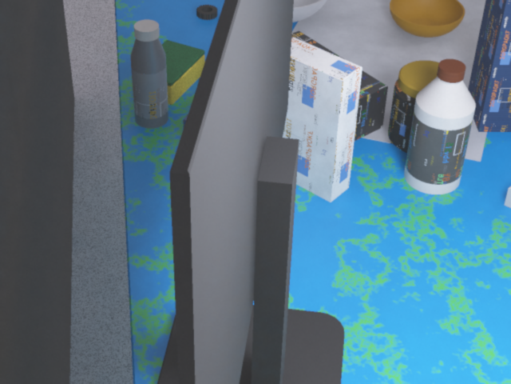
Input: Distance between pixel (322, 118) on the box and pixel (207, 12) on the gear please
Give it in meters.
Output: 0.453
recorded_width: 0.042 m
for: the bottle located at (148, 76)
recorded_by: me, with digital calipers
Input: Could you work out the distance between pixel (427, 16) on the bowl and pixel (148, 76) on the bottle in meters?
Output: 0.499
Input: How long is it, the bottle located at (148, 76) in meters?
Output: 0.141
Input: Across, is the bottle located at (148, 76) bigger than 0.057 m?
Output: no
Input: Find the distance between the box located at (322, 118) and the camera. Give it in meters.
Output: 1.028
